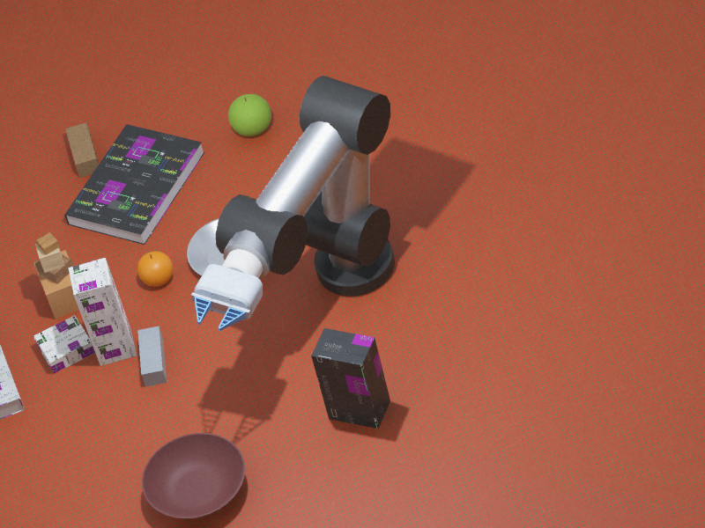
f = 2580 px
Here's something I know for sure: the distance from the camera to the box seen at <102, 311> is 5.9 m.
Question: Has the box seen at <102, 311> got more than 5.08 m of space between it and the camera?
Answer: Yes

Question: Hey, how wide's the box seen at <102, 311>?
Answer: Approximately 0.1 m

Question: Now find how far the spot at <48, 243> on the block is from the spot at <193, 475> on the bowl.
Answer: Approximately 0.69 m

